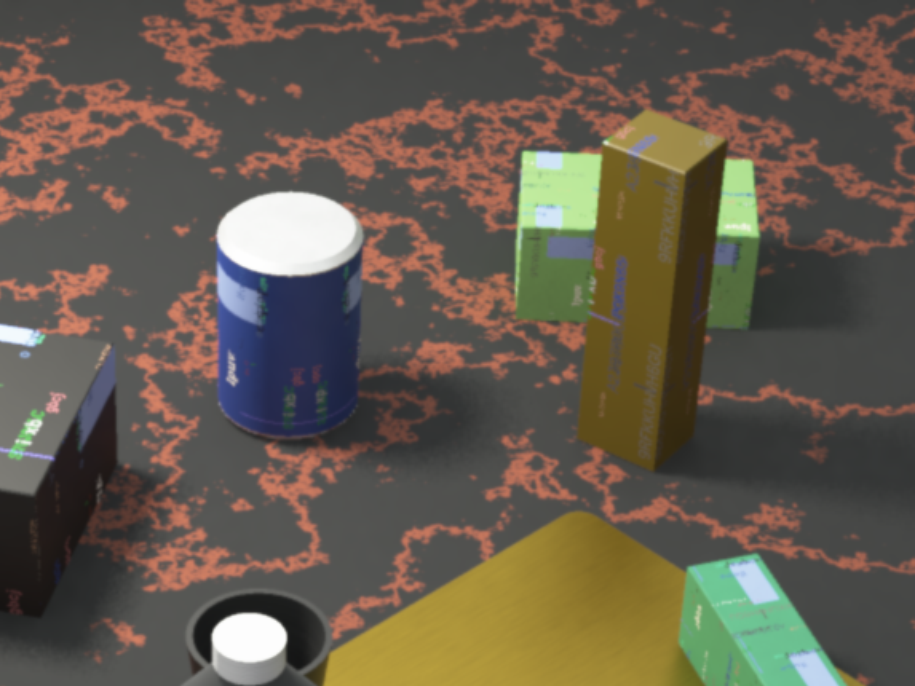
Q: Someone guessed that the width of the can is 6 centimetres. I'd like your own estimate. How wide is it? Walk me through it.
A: Depth ~ 160.4 cm
Endpoints: (217, 316), (360, 316)
Apparent span = 360 - 217 = 143 px
Focal length ~ 3140 px
True span = depth * apparent span / focal length = 160.4 * 143 / 3140 = 7.3 cm
